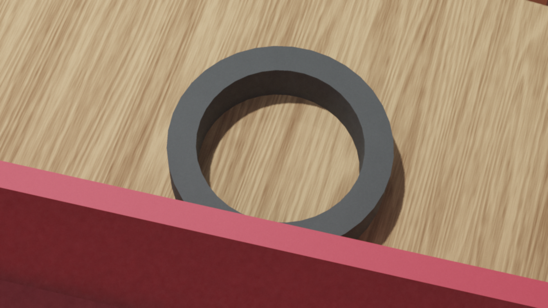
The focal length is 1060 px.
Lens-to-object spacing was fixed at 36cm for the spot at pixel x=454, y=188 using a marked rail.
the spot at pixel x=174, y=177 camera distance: 34cm
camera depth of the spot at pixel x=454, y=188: 36cm
